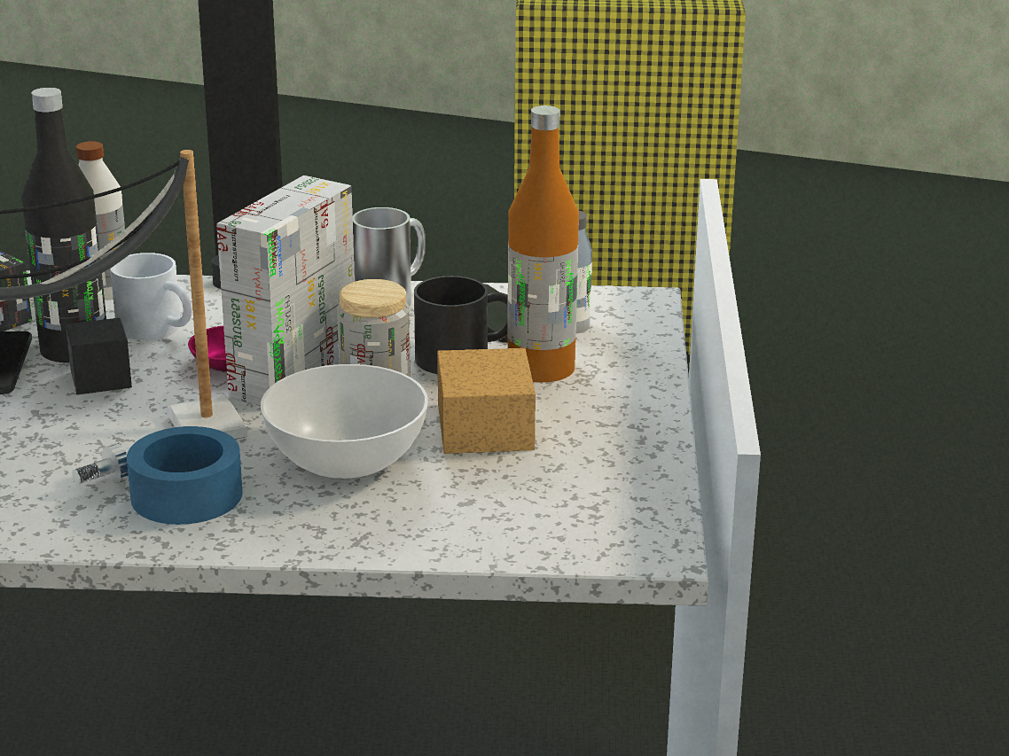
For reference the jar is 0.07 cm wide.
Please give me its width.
About 0.07 metres, going by the photo. Is 0.07 cm a typo?

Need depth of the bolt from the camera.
About 1.81 metres.

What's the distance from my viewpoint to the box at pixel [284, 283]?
About 1.92 metres.

